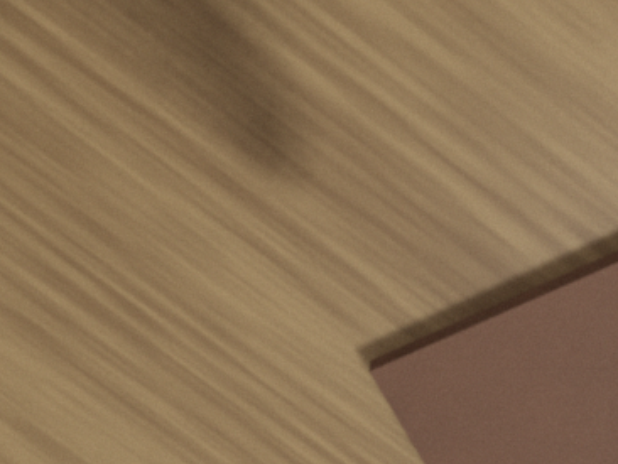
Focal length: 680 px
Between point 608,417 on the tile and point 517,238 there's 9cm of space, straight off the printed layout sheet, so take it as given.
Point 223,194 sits 31cm from the camera.
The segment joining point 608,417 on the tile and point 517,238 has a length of 9cm.
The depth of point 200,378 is 34cm.
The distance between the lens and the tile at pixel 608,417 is 31cm.
